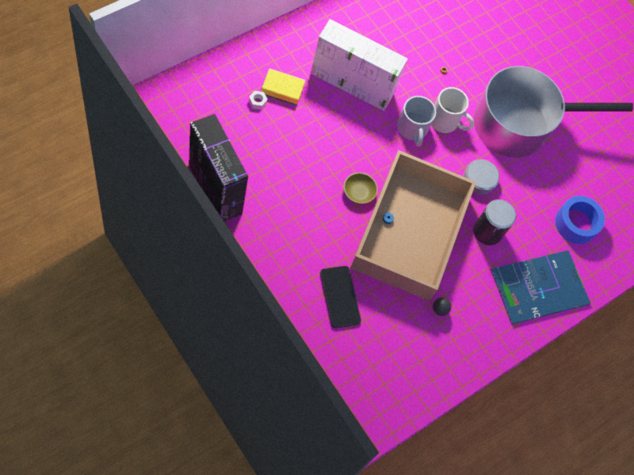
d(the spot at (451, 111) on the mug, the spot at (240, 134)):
1.8 feet
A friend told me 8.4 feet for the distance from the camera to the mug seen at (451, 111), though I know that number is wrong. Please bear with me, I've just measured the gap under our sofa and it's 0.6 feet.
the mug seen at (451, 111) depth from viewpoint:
8.1 feet
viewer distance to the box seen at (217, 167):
6.9 feet
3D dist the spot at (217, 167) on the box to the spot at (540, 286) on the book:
2.7 feet
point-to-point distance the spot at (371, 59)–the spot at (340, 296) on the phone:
1.9 feet
